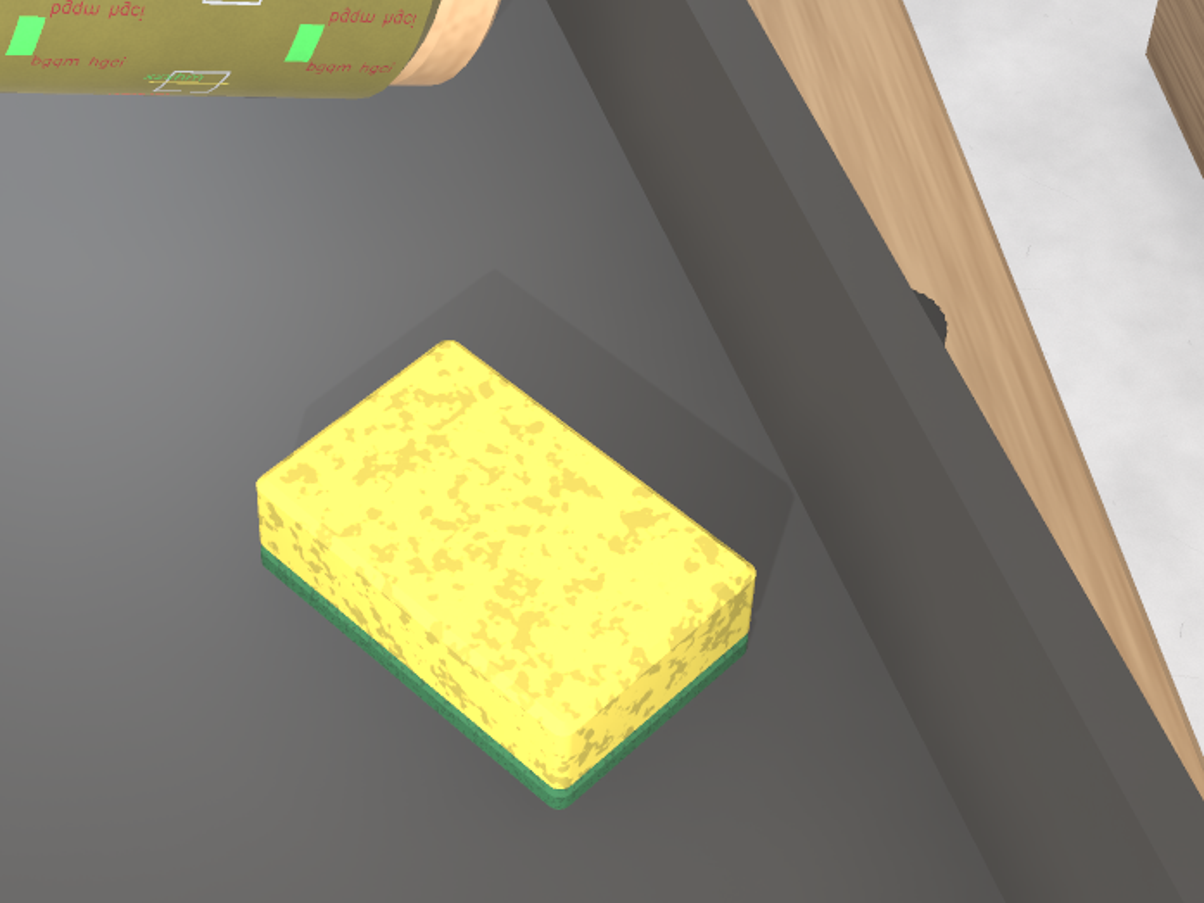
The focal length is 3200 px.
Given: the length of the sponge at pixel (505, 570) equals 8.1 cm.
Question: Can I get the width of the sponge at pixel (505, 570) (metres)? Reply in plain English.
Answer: Edge to edge, the sponge at pixel (505, 570) spans 0.055 m.

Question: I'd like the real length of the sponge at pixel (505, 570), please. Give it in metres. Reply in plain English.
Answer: The span of the sponge at pixel (505, 570) along its longest direction is 0.081 m.

